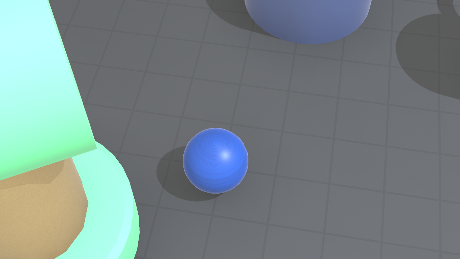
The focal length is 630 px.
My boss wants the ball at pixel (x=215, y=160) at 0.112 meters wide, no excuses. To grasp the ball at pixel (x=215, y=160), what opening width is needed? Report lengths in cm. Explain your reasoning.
Distance ≈ 37.2 cm
Edges: (183, 163), (248, 157)
Span in the image = √((248 - 183)² + (163 - 157)²) = 65 px
True span = distance · span in the image / focal length = 37.2 · 65 / 630 = 3.8 cm
